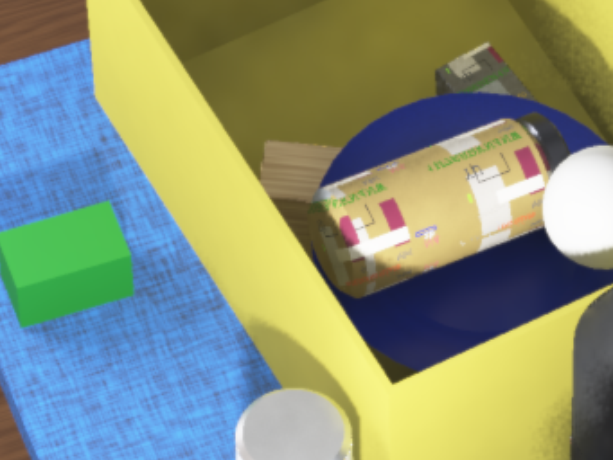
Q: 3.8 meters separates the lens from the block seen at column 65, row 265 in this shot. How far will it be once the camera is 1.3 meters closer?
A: 2.5 meters
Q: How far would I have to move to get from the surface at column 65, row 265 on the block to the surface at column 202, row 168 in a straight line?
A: approximately 0.1 meters
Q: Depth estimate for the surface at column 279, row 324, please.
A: approximately 3.7 meters
